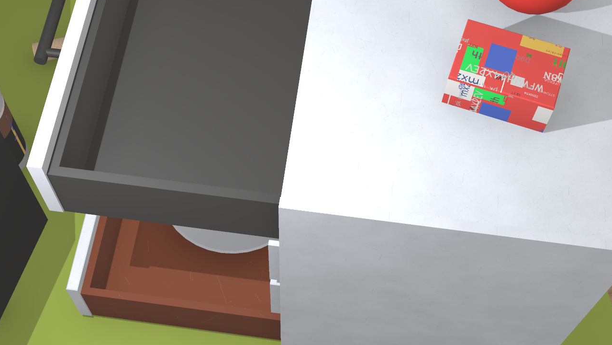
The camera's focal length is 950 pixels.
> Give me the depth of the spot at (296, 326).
94 centimetres
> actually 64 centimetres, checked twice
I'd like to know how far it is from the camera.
64 centimetres
